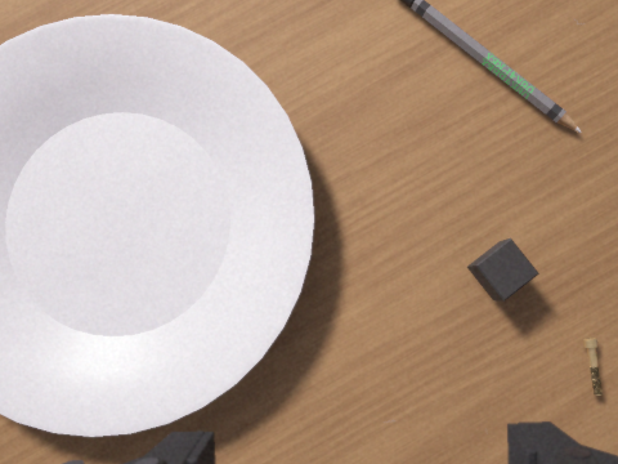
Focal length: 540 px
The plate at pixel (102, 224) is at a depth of 26.4 cm.
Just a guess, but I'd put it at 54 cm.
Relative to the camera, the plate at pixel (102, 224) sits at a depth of 26.4 cm.
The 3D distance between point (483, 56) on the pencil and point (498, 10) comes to 2.9 cm.
